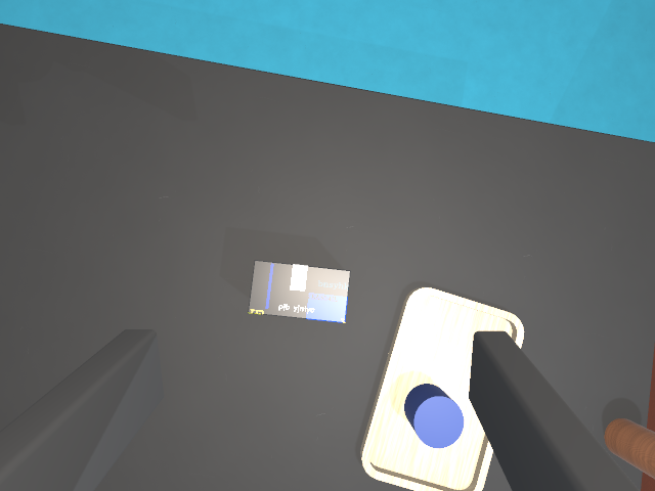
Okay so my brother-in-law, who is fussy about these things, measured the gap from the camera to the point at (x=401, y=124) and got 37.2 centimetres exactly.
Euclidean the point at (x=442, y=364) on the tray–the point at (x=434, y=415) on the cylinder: 5.1 centimetres.
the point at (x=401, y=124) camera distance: 37.2 centimetres.
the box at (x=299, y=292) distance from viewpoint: 30 centimetres.
